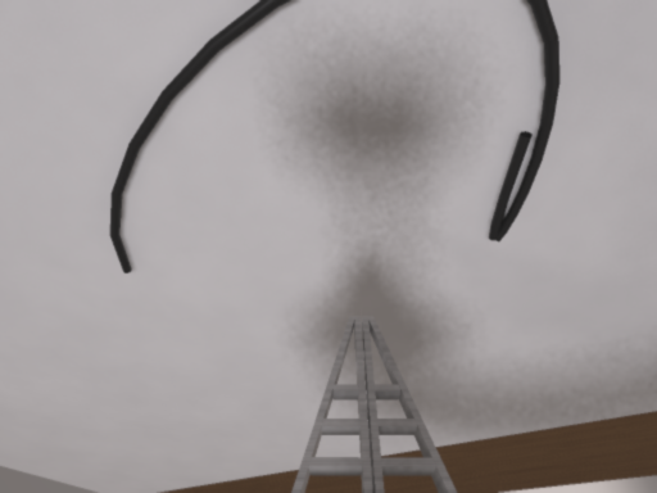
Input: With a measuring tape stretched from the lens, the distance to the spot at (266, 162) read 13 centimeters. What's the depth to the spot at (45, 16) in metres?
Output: 0.101 metres.
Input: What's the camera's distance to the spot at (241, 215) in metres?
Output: It's 0.147 metres away.
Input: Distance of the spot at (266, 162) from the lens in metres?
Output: It's 0.13 metres away.
